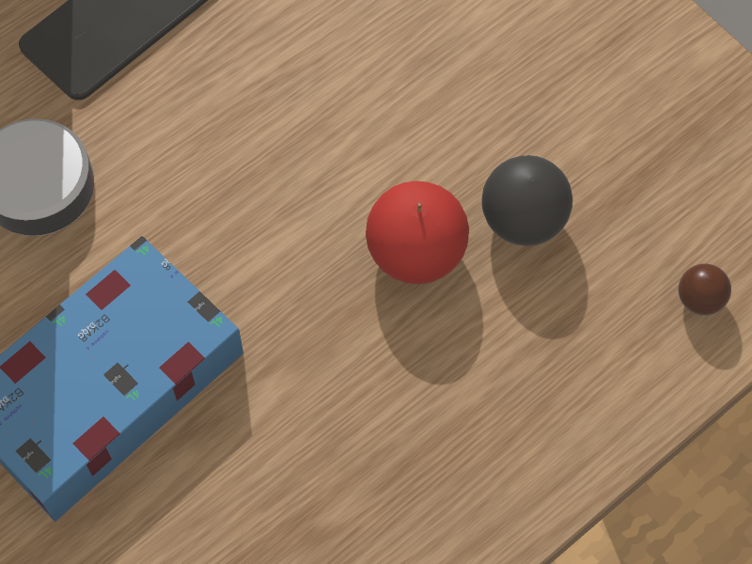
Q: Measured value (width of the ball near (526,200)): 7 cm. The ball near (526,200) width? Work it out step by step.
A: True span = 7.0 cm (as stated)
There's nothing to calculate: the width is 7.0 cm.
